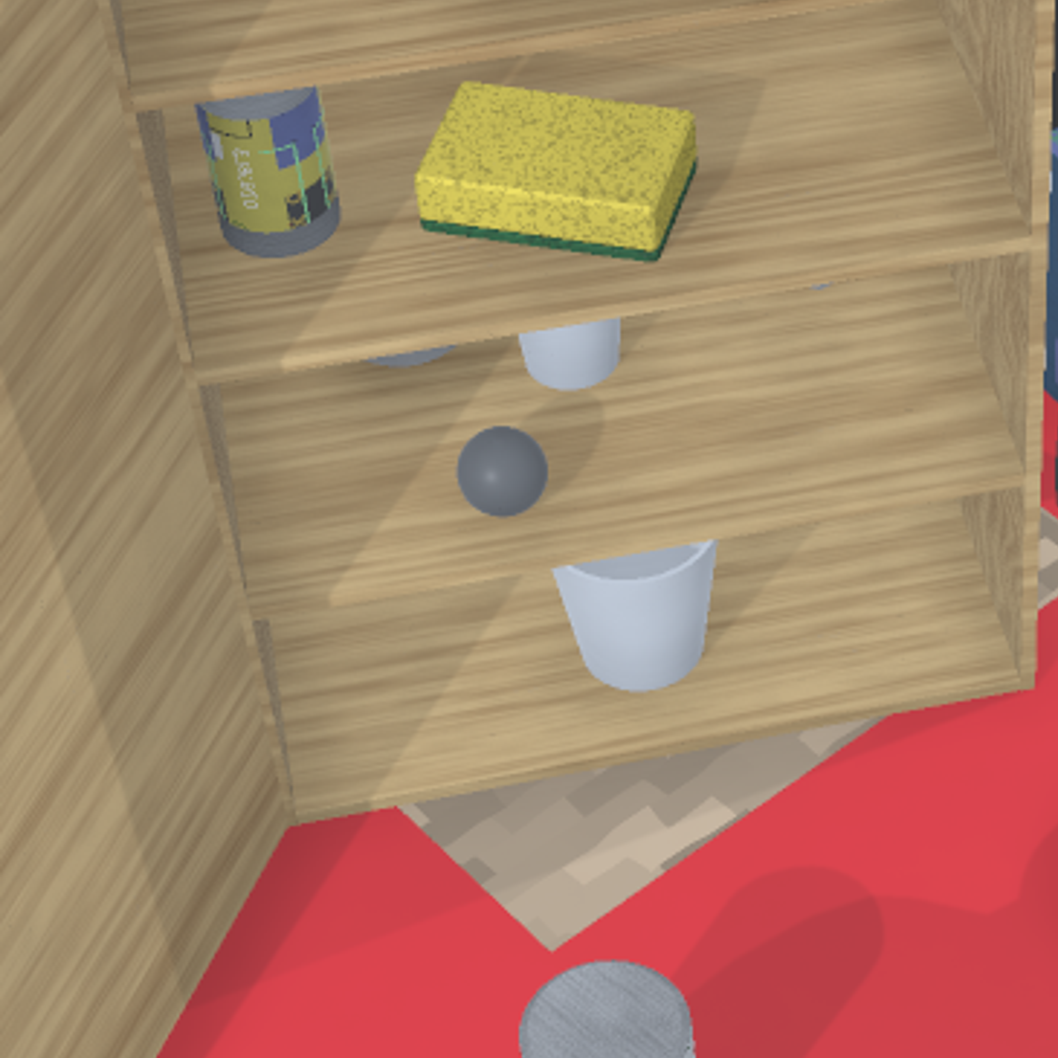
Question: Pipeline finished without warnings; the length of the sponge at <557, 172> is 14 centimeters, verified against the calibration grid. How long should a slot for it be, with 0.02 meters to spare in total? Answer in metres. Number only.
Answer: 0.16

